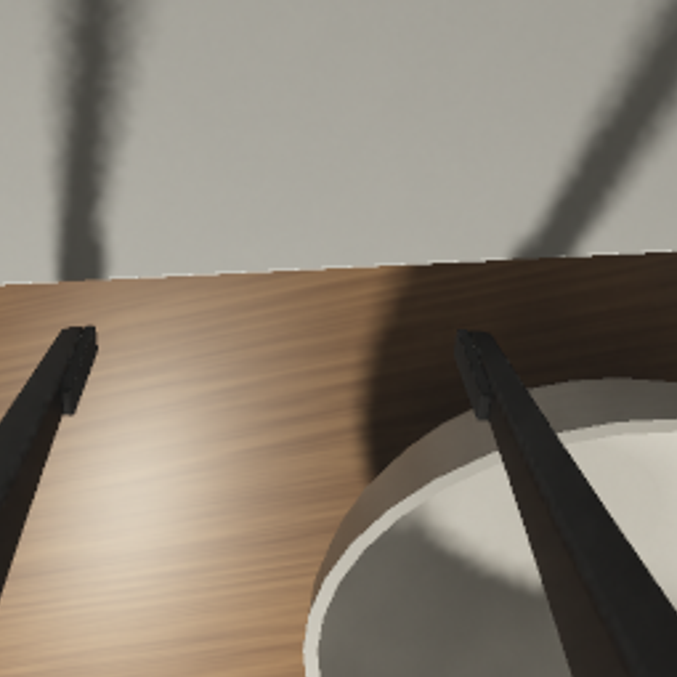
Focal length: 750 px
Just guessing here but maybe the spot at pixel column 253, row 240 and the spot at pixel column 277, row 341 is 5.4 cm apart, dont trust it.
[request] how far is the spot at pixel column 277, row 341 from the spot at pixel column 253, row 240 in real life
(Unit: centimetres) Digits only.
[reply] 5.6
